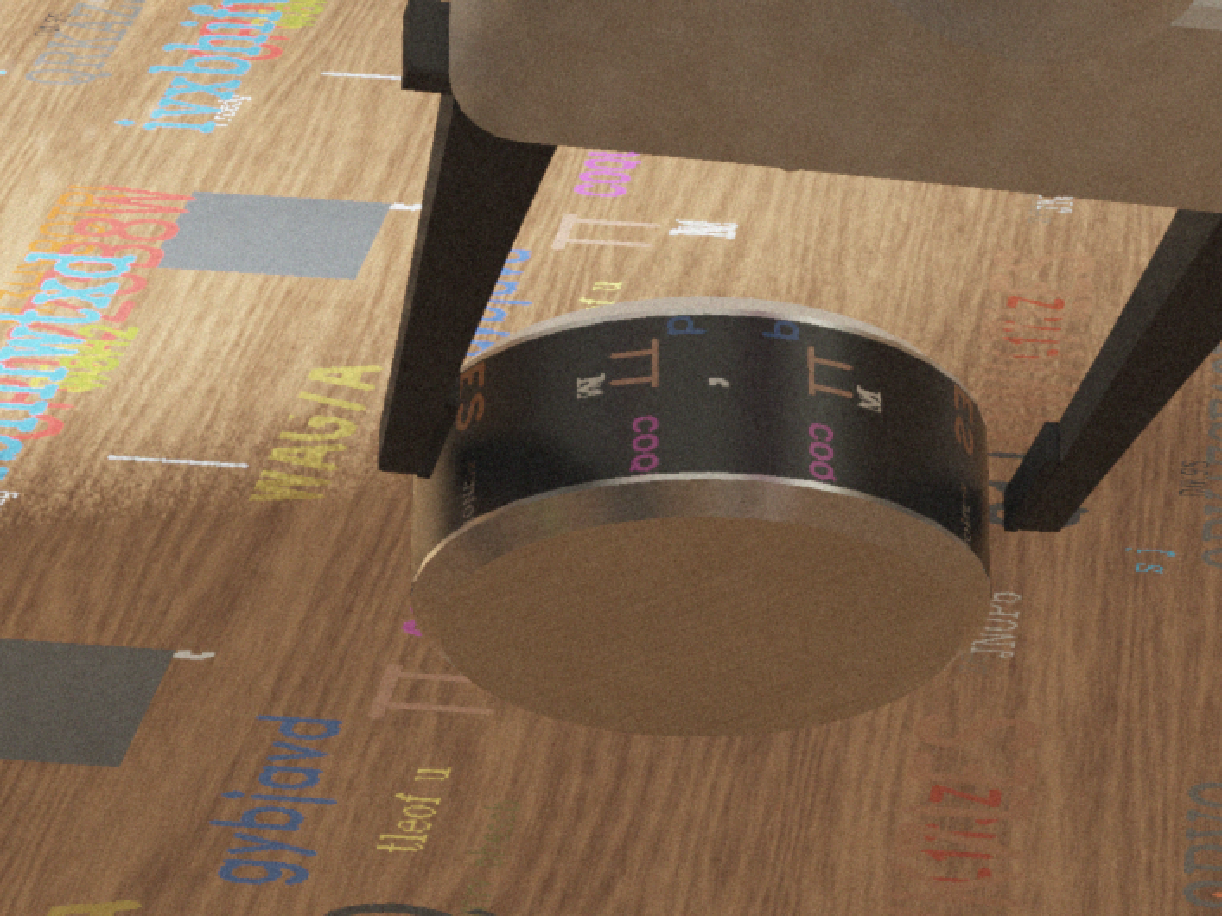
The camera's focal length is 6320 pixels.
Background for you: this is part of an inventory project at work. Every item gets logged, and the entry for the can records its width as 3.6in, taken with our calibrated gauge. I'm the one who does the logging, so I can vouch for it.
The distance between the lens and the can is 38.4in.
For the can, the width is 3.6in.
